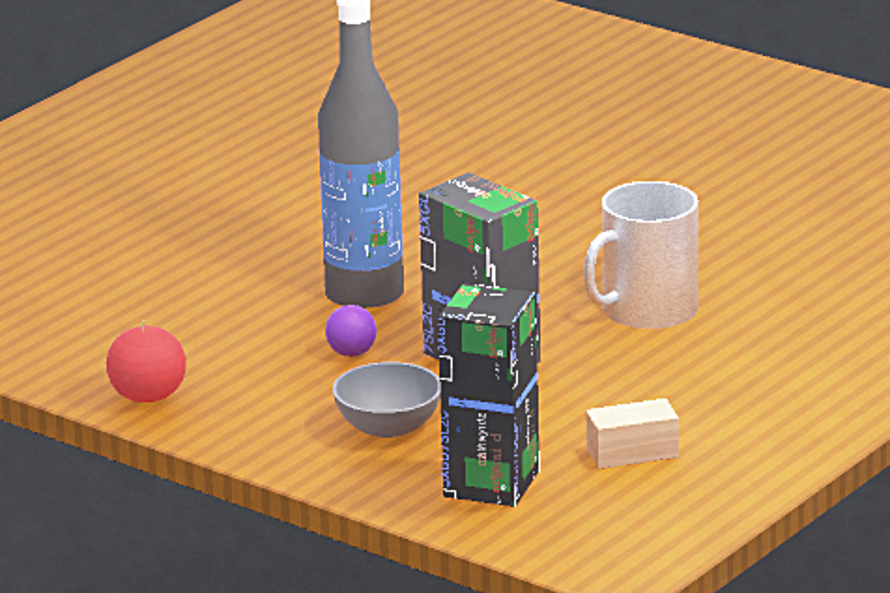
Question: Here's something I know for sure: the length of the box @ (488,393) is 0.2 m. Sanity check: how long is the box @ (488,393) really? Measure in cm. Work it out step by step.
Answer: Physical size = 20.0 cm (your figure)
So the length is 20.0 cm.
